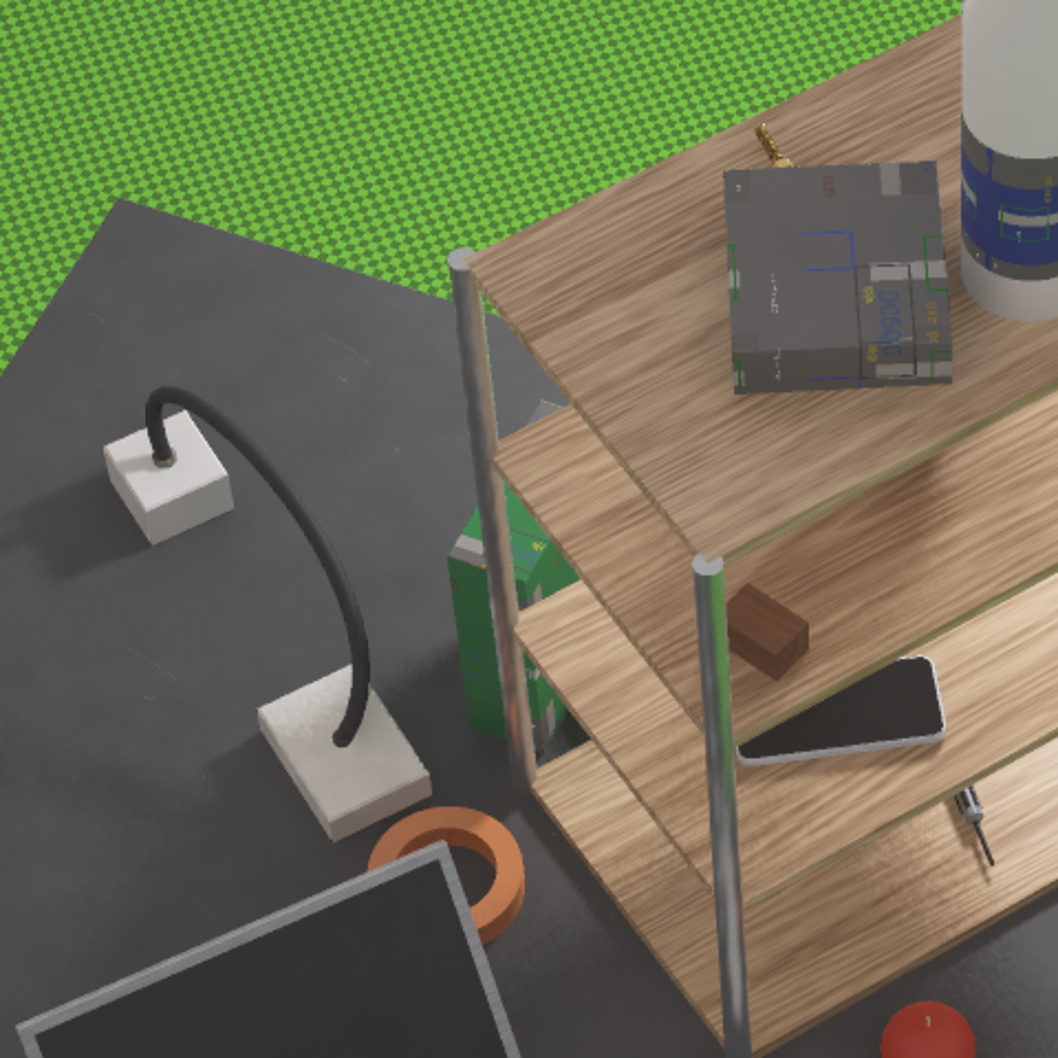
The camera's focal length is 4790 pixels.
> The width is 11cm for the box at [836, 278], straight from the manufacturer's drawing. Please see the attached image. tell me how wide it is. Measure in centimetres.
11
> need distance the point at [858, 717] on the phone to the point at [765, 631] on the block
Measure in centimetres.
20
